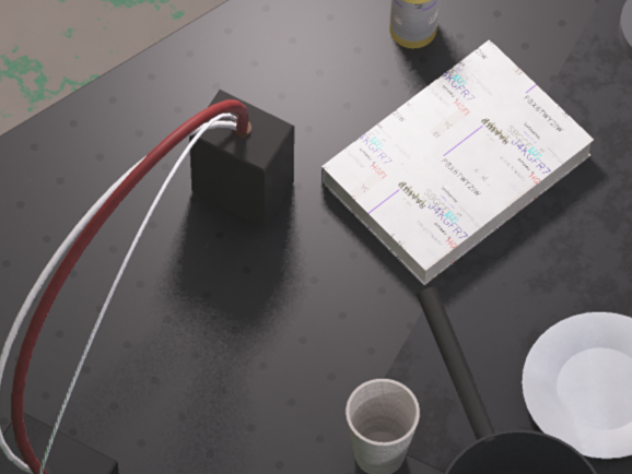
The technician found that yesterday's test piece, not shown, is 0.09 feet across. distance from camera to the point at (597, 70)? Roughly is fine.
I'd say 12 feet.
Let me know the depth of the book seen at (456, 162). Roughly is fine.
I'd say 11 feet.
